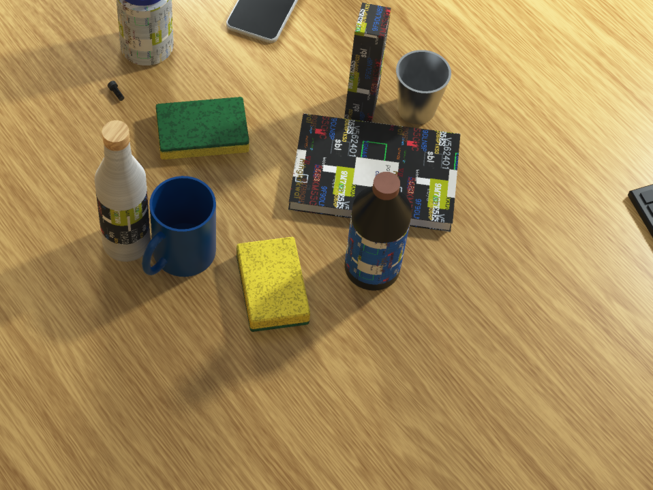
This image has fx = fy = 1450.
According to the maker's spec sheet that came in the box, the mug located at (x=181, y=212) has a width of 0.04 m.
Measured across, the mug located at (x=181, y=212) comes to 0.04 m.
